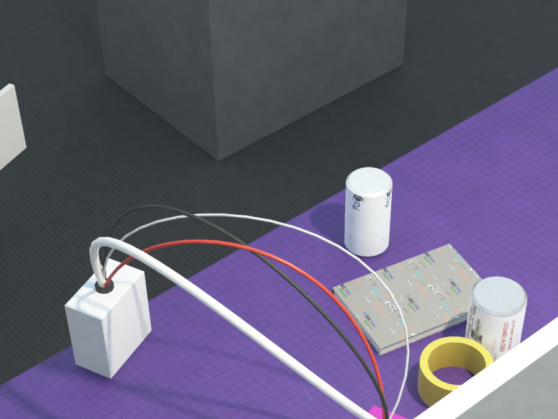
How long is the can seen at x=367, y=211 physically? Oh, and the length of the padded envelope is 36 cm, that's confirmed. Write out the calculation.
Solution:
Depth ≈ 185.3 cm
Edge pixels: (366, 256), (369, 168)
Span in the image = √((369 − 366)² + (256 − 168)²) = 88 px
Focal length ≈ 1280 px
Real span = depth × span in the image / focal length = 185.3 × 88 / 1280 = 12.7 cm
